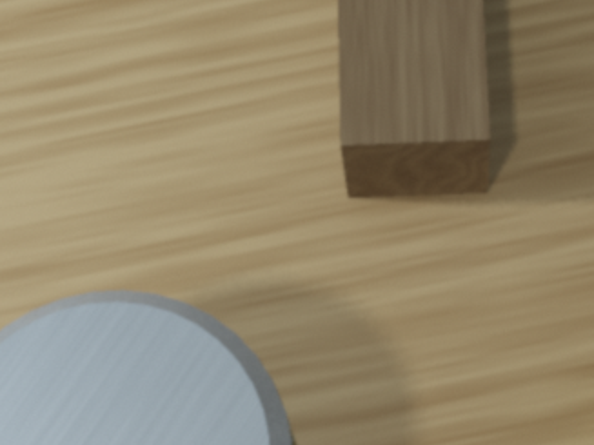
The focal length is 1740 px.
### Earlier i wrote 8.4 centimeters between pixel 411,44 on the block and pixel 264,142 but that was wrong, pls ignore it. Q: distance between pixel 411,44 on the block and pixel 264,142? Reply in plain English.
Straight line: 5.5 centimeters.

